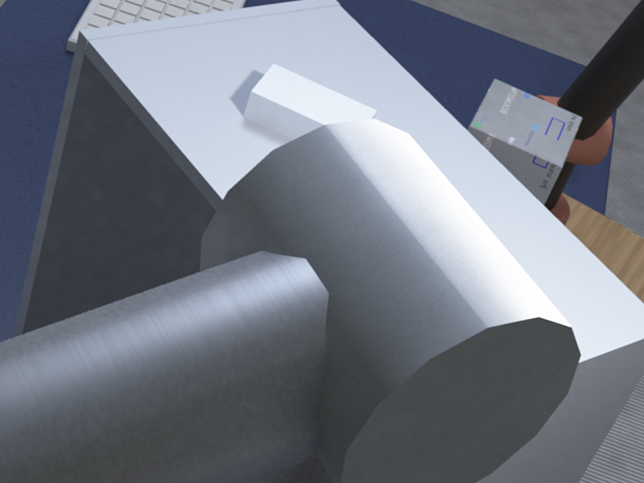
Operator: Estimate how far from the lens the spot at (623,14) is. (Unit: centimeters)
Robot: approximately 374.4 cm
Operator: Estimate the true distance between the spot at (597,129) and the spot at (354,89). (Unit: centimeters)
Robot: approximately 36.9 cm
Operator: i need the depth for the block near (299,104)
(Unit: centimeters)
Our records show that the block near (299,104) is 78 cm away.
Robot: 78 cm
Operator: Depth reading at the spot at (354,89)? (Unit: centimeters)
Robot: approximately 83.7 cm
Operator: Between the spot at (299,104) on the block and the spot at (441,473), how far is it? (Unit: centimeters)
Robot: approximately 45 cm
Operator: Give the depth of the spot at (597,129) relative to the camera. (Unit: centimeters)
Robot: approximately 112.4 cm
